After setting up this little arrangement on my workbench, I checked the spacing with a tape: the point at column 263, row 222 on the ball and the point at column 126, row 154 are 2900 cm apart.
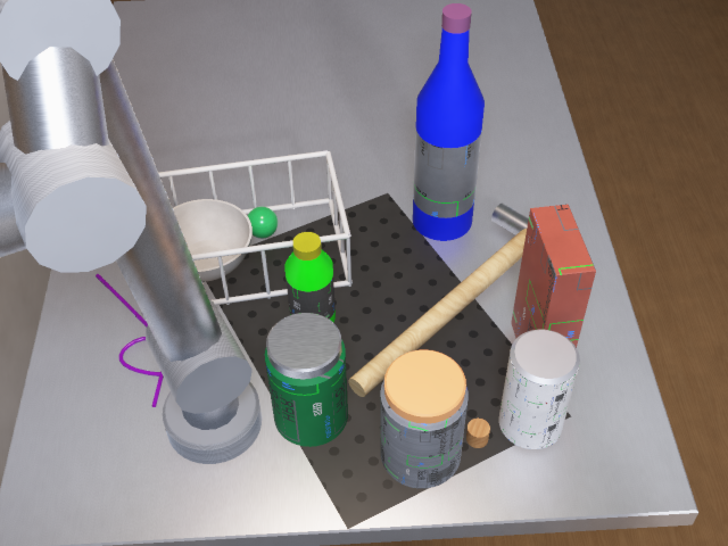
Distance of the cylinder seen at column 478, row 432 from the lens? 94.3 cm
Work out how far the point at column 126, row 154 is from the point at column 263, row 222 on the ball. It looks closer to 47.7 cm, so I'd double-check that 2900 cm.
